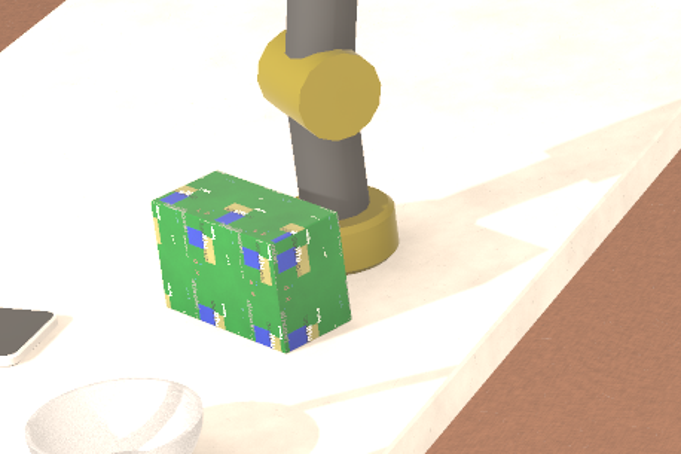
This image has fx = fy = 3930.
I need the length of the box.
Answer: about 0.14 m
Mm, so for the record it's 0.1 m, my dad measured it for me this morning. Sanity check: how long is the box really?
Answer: 0.1 m
